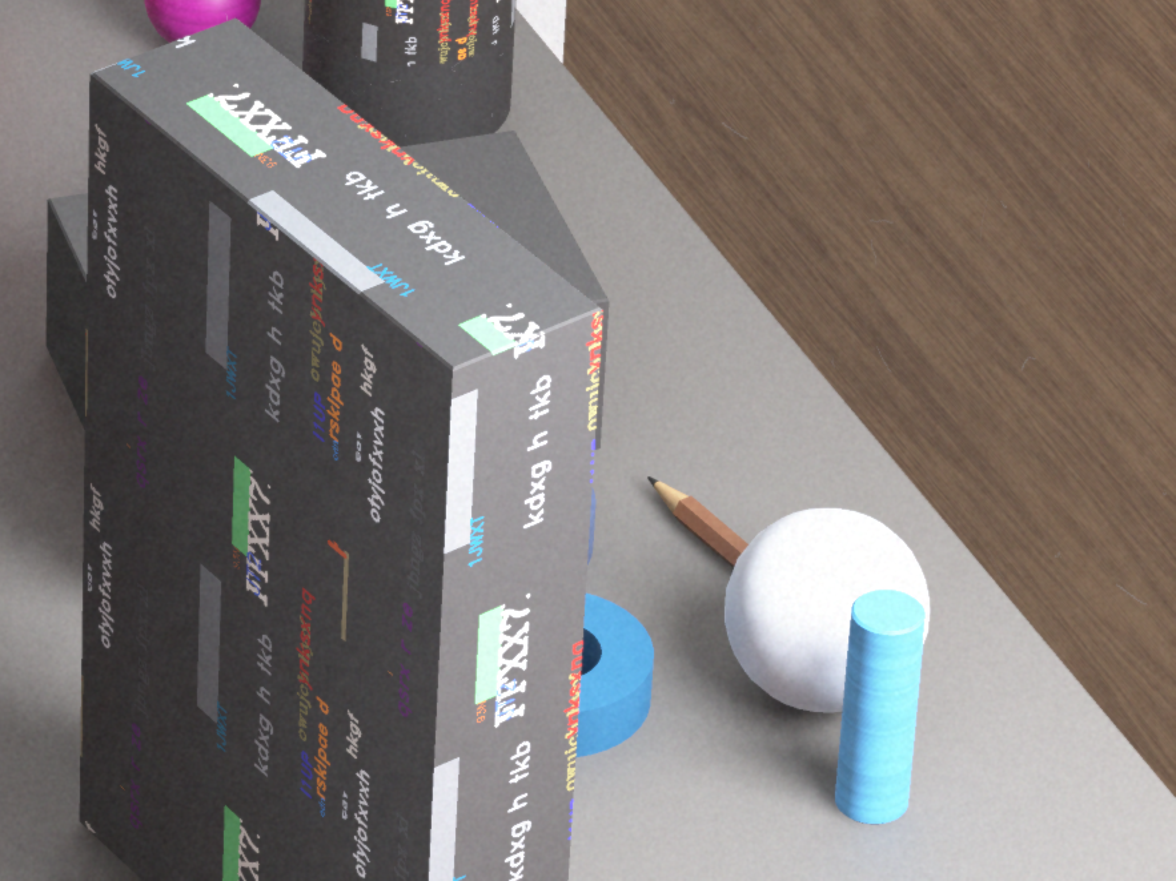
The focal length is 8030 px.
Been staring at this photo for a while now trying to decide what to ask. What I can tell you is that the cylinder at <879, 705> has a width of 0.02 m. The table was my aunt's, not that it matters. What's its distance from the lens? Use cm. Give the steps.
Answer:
Real size ≈ 2.0 cm (given)
Opposite edges: (843, 703), (915, 709)
Apparent size = √((915 − 843)² + (709 − 703)²) = 72 px
Distance from the camera = focal length × real size / apparent size = 8030 × 2.0 / 72 = 223.1 cm
